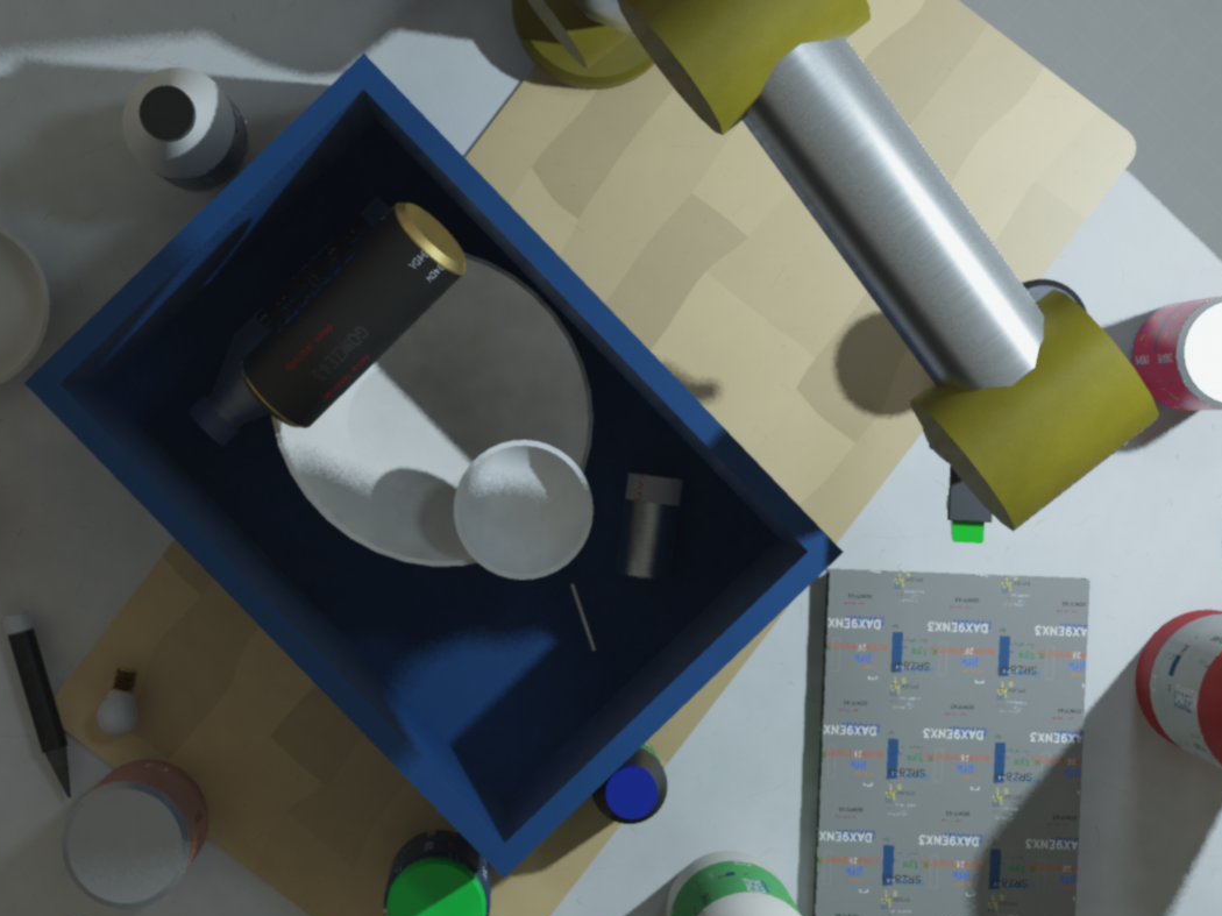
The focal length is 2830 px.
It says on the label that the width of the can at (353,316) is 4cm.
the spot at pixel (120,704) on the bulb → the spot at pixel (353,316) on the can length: 25cm
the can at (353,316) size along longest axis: 11cm
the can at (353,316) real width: 4cm
